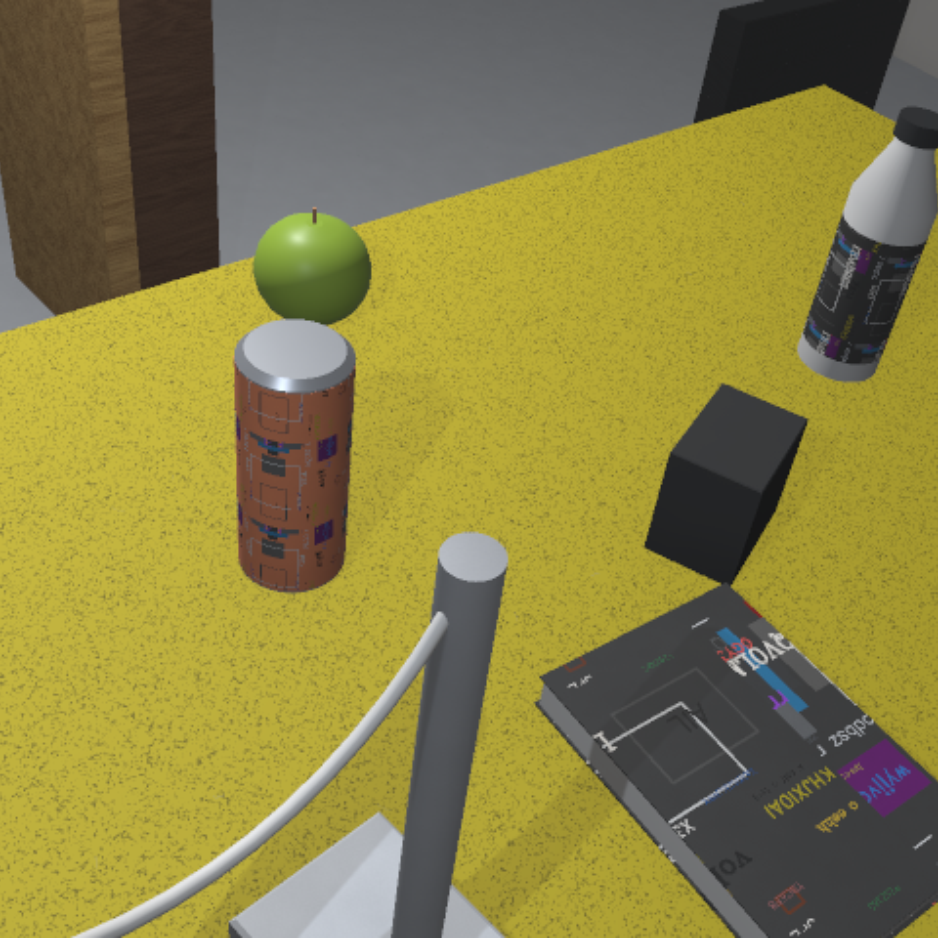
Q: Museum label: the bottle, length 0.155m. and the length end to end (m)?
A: 0.155
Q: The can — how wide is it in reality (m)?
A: 0.043
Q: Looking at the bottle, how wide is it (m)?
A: 0.047
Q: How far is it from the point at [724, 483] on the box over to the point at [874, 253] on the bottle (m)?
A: 0.197
